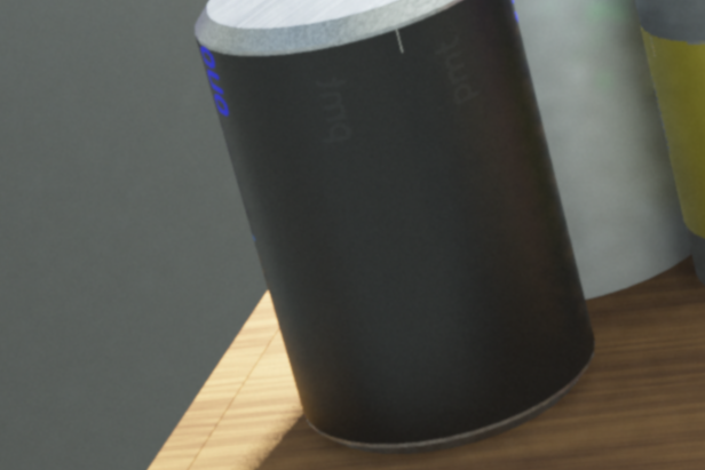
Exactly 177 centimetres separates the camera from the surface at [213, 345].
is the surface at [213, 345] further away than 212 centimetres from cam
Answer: No.
